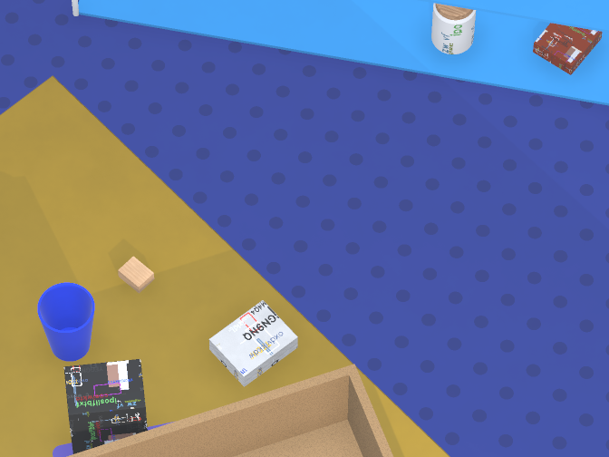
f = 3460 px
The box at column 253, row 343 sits 4.22 metres from the camera.
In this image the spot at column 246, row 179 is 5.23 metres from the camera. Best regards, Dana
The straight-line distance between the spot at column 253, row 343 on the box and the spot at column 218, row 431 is 0.16 metres.
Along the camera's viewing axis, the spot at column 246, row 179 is 5.23 metres out.
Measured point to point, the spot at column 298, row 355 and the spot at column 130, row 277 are 0.23 metres apart.
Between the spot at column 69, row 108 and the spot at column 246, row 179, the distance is 0.84 metres.
